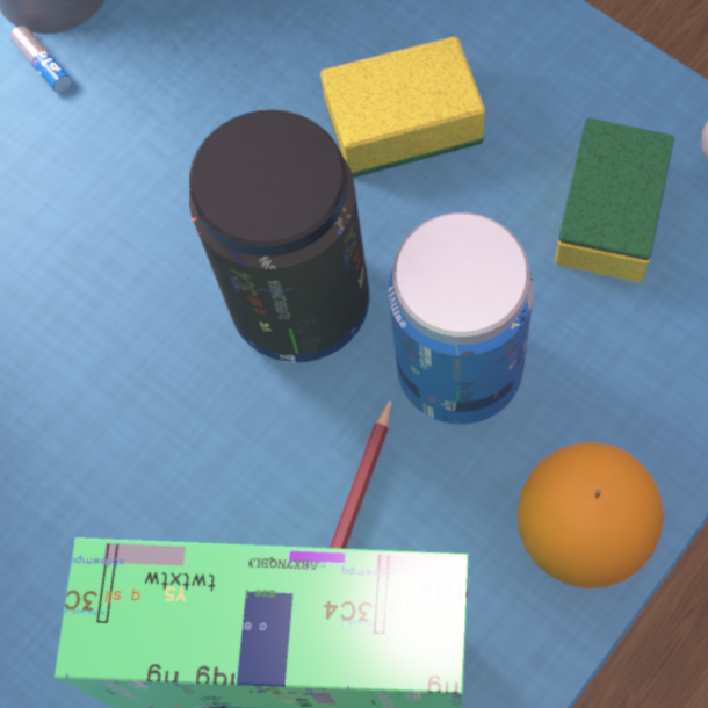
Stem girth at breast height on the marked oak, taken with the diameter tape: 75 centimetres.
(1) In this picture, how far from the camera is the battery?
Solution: Around 84.5 centimetres.
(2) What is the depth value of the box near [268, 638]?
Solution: Somewhere near 53.7 centimetres.
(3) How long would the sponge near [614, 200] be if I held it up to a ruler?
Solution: 9.4 centimetres end to end.
